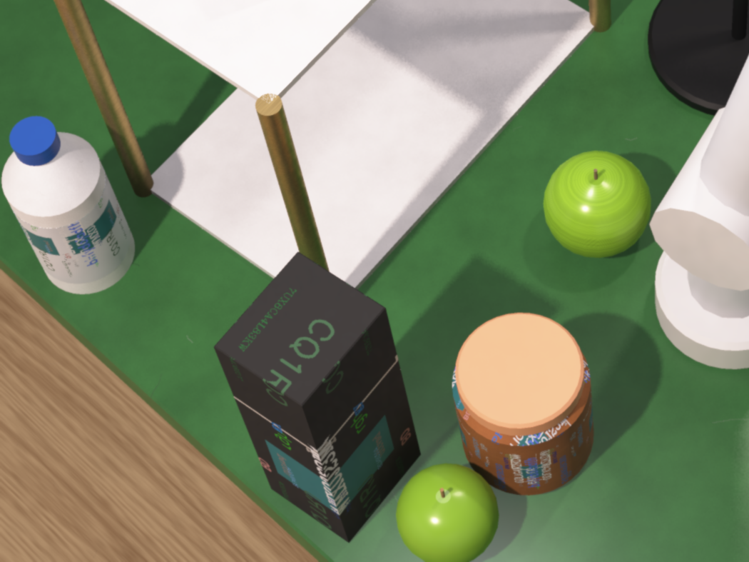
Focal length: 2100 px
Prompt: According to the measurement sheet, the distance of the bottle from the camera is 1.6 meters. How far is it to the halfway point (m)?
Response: 0.8 meters.

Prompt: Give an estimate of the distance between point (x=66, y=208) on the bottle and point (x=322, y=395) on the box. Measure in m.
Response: 0.322 meters.

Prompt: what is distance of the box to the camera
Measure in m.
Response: 1.396 meters.

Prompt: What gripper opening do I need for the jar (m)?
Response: 0.098 meters.

